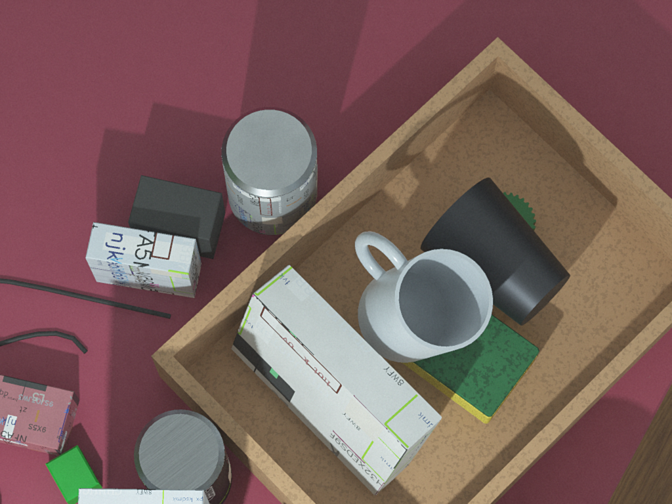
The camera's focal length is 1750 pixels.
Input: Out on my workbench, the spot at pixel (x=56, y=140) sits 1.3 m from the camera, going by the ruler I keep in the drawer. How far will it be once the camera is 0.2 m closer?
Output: That comes to 1.1 m.
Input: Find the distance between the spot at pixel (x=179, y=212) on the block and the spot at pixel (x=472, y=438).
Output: Straight line: 0.26 m.
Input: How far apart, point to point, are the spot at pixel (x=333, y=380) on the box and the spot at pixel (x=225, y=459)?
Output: I get 0.09 m.
